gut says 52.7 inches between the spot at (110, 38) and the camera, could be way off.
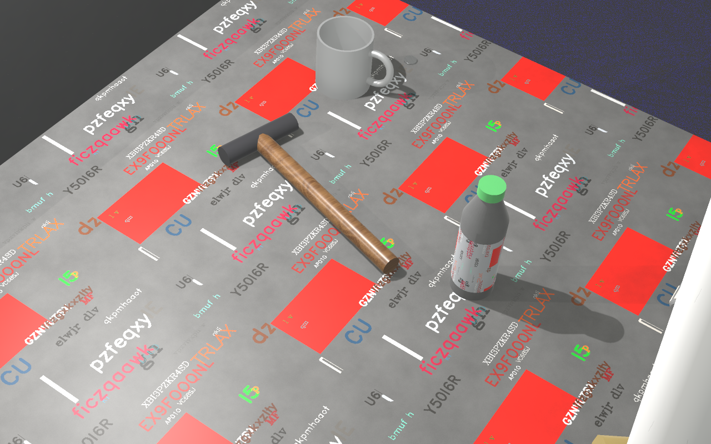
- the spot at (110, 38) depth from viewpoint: 62.4 inches
